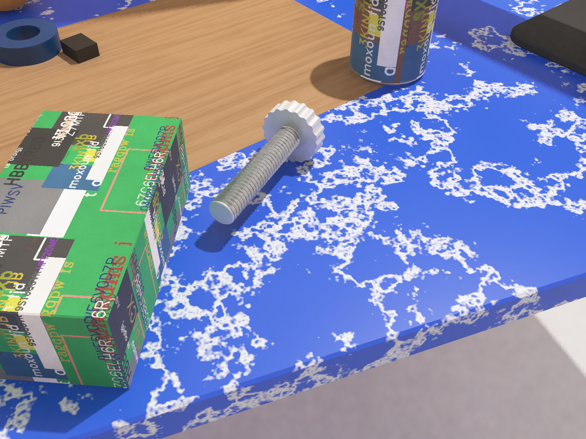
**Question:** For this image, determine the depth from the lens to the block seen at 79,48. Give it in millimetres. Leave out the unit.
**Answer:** 578

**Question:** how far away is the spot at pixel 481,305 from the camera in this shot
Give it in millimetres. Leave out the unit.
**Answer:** 374

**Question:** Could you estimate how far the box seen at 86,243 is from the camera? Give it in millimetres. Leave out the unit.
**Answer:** 320

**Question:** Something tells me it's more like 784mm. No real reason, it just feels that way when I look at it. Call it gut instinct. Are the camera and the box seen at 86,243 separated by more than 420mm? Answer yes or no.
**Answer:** no

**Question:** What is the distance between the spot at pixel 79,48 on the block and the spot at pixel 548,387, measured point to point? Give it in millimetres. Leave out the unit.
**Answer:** 942

